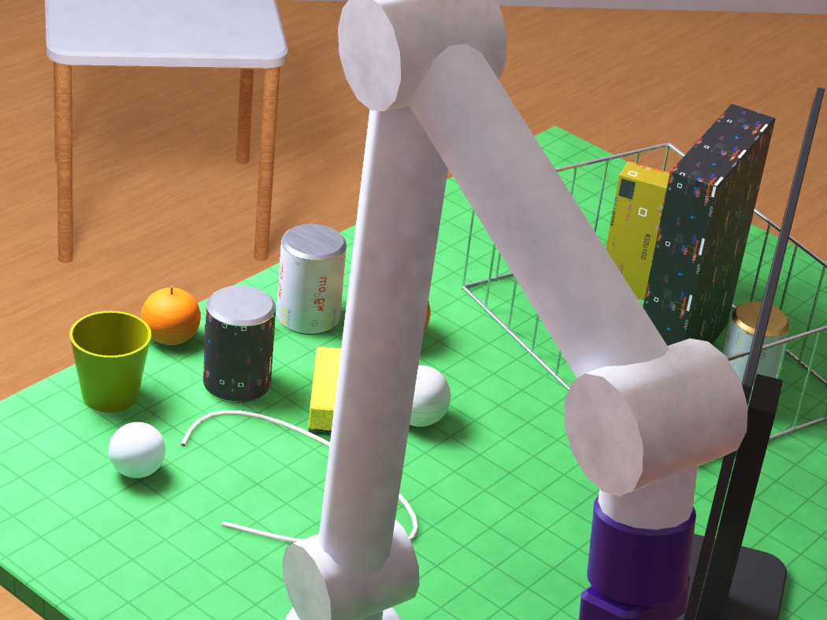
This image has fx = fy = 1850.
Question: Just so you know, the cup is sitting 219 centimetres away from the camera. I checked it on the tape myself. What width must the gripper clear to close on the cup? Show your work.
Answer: Depth ≈ 219.0 cm (as stated)
Opposite edges: (75, 361), (145, 361)
Span in pixels = 145 - 75 = 70 px
Real span = depth × span in pixels / focal length = 219.0 × 70 / 1850 = 8.3 cm
